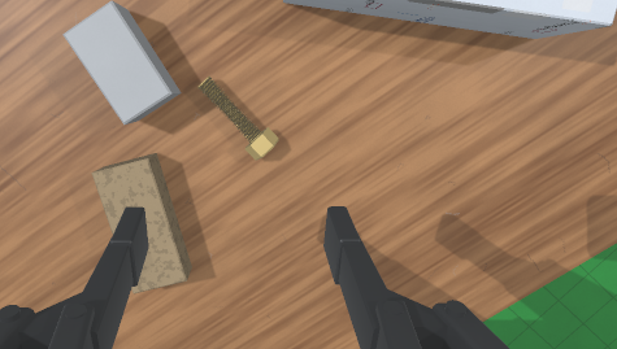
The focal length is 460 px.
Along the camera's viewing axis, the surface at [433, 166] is 10.9 in out.
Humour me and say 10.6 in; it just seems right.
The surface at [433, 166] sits 10.9 in from the camera.
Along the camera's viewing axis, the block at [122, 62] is 8.5 in out.
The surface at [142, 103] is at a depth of 8.7 in.
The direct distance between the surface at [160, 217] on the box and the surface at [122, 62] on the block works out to 3.3 in.
